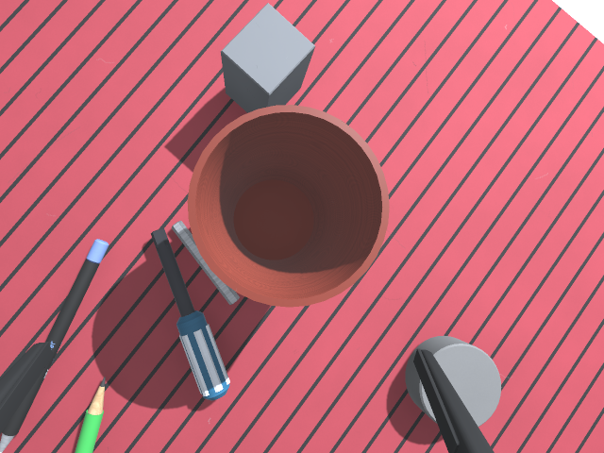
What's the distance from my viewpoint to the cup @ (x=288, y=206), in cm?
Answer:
23.6 cm
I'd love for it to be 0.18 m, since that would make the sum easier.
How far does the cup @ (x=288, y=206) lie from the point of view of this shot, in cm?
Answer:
23.6 cm
